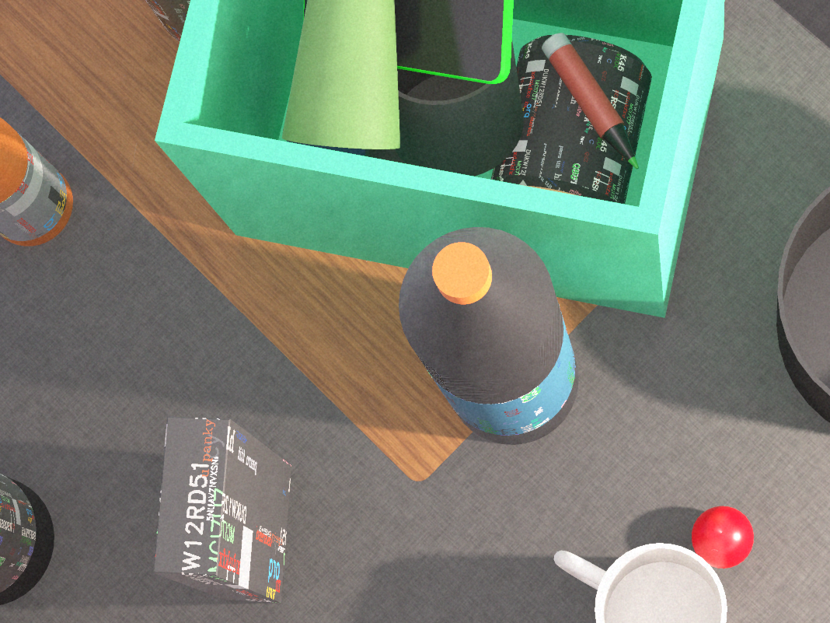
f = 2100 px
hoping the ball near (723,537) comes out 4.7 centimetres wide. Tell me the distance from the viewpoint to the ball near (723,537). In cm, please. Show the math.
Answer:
Physical size ≈ 3.9 cm
Endpoints: (700, 514), (744, 558)
Size in pixels = √((744 − 700)² + (558 − 514)²) = 62 px
Depth = focal length × physical size ÷ size in pixels = 2100 × 3.9 ÷ 62 = 132.1 cm
